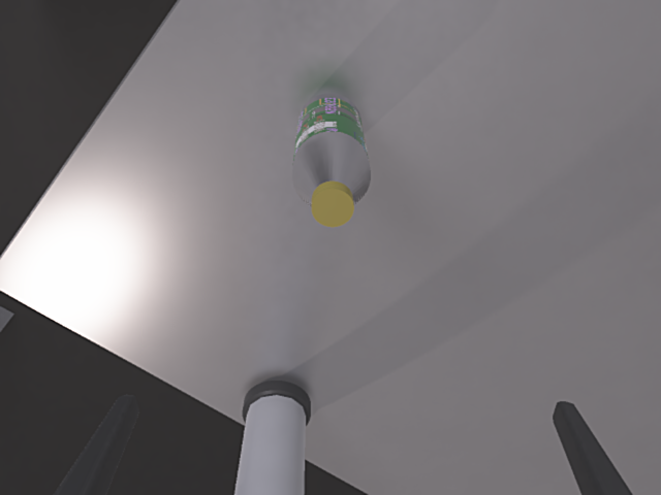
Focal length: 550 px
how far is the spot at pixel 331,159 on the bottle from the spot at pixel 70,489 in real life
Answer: 0.328 metres
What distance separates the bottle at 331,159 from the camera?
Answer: 0.401 metres
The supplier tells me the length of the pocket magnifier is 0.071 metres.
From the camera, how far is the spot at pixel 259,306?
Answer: 0.647 metres
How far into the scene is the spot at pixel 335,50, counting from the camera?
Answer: 0.495 metres
